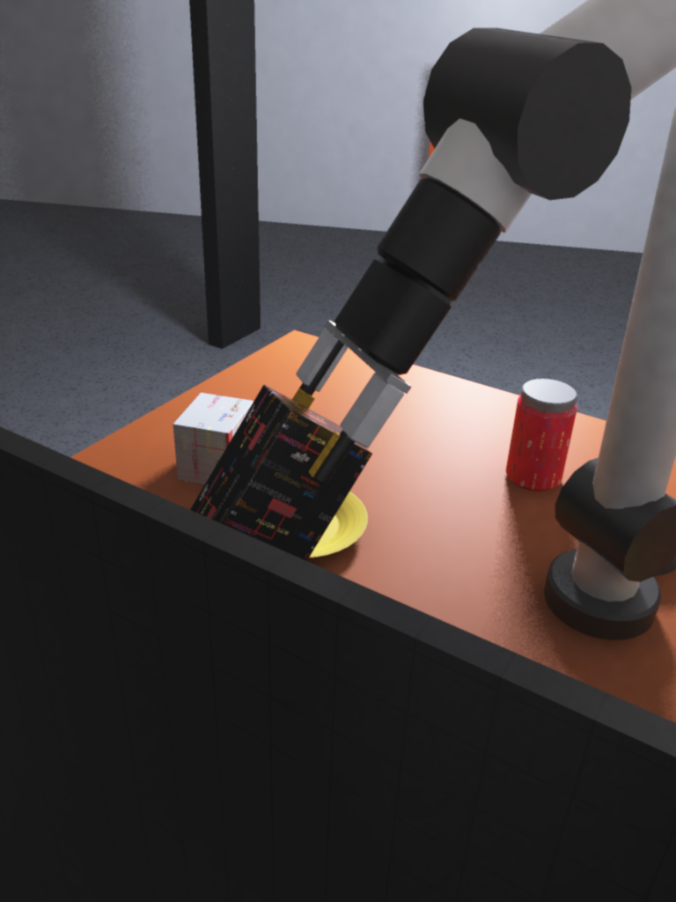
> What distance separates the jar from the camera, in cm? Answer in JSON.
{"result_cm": 104.8}
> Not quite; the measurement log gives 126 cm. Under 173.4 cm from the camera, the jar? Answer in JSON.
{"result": true}
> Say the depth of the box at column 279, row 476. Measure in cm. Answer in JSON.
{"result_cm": 66.9}
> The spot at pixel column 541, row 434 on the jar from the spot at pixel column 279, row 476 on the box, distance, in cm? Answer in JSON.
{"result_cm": 69.6}
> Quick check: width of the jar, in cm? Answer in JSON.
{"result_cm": 9}
